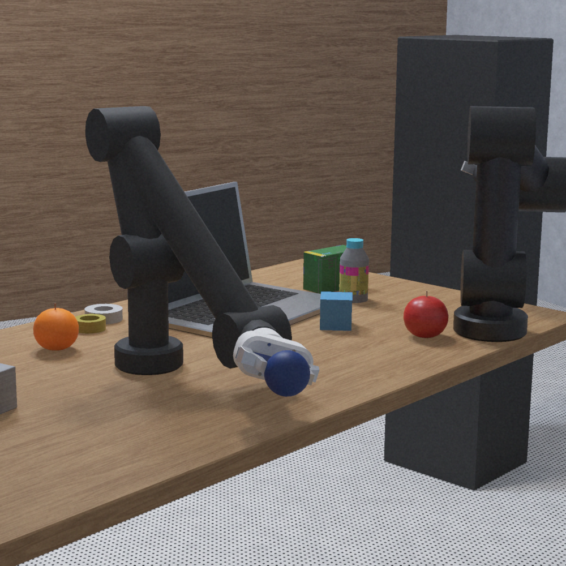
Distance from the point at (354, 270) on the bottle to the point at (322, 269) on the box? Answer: about 8 centimeters
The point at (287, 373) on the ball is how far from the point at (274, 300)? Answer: about 66 centimeters
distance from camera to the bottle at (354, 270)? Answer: about 211 centimeters
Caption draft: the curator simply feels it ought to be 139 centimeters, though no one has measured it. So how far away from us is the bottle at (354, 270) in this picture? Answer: about 211 centimeters
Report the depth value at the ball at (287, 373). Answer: about 143 centimeters
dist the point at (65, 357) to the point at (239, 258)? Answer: about 50 centimeters
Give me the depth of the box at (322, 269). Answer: about 218 centimeters
